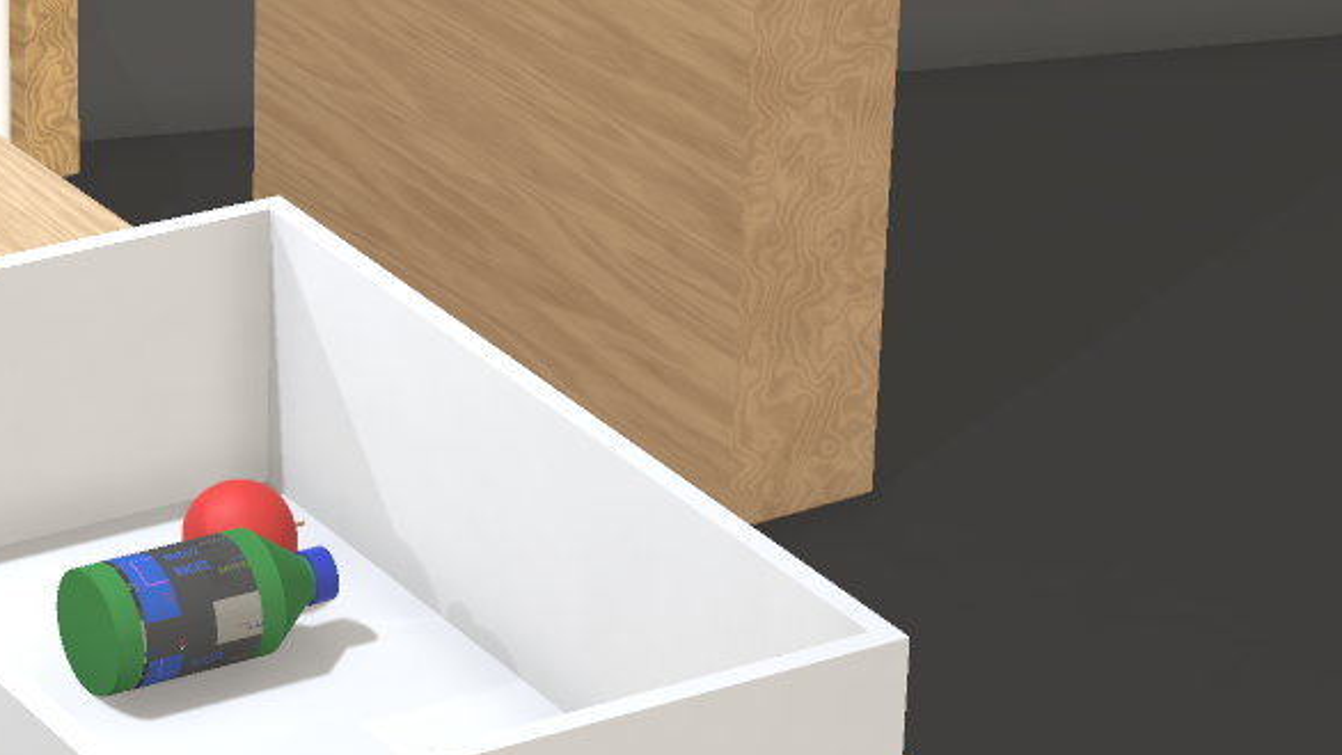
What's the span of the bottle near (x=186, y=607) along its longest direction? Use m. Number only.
0.15
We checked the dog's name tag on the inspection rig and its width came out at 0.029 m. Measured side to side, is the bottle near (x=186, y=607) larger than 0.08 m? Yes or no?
No
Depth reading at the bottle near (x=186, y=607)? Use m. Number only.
3.15
